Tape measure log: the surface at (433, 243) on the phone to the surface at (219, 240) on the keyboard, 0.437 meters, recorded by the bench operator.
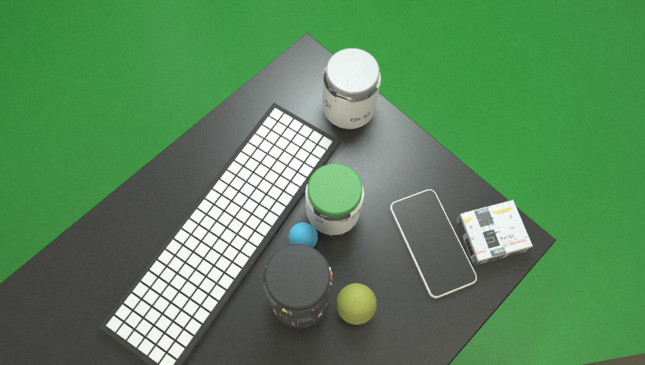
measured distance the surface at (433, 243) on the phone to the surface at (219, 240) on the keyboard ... 0.437 meters
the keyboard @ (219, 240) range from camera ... 1.147 meters
